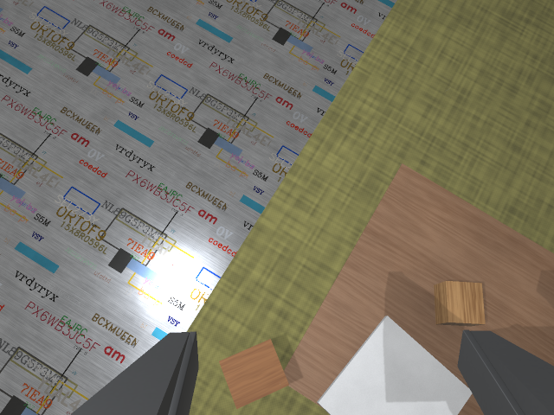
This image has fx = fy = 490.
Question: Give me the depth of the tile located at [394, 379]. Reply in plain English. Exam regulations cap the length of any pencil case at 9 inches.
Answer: Somewhere near 17 inches.

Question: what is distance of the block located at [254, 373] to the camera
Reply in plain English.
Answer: Estimated at 15 inches.

